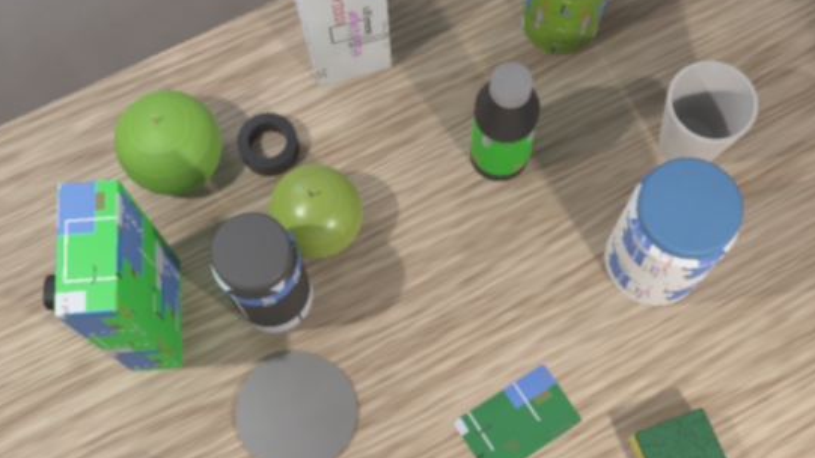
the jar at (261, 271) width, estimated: 0.058 m.
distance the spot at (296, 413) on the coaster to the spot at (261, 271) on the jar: 0.144 m.
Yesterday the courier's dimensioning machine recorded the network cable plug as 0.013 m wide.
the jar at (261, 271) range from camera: 0.695 m.
